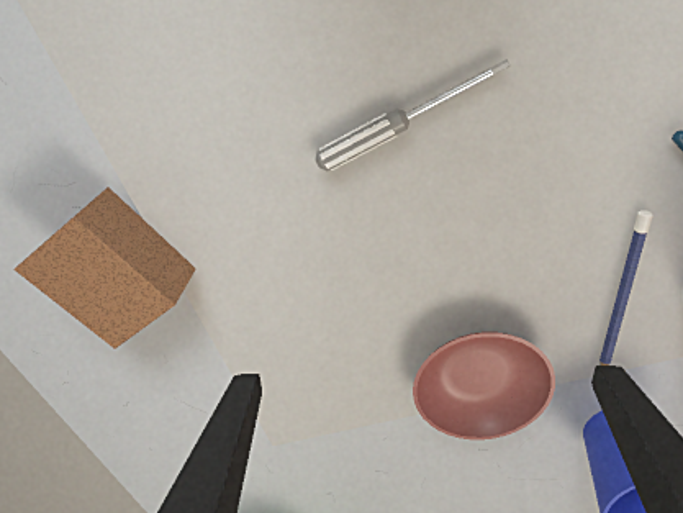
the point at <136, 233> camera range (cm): 35.9
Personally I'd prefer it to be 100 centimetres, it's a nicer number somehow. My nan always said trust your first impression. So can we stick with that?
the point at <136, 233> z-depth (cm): 35.9
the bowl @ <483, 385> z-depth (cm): 42.2
